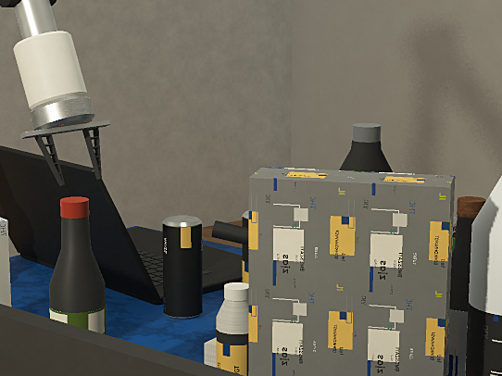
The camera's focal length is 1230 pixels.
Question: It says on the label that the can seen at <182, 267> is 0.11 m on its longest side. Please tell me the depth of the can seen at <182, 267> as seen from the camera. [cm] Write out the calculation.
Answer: Physical size = 11.0 cm (from the question)
Edge pixels: (181, 216), (183, 318)
Apparent size = √((183 - 181)² + (318 - 216)²) = 102 px
Depth = focal length · physical size / apparent size = 1230 · 11.0 / 102 = 132.6 cm
